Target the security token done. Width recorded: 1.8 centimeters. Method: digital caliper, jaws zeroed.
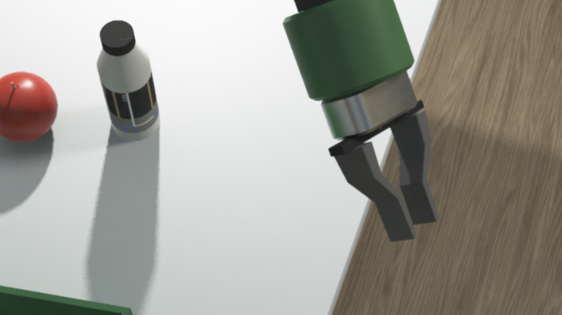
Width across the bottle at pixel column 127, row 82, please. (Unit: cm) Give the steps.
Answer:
Distance ≈ 88.6 cm
Opposite edges: (101, 85), (153, 75)
Apparent span = √((153 − 101)² + (85 − 75)²) = 53 px
Focal length ≈ 980 px
True span = distance × apparent span / focal length = 88.6 × 53 / 980 = 4.8 cm
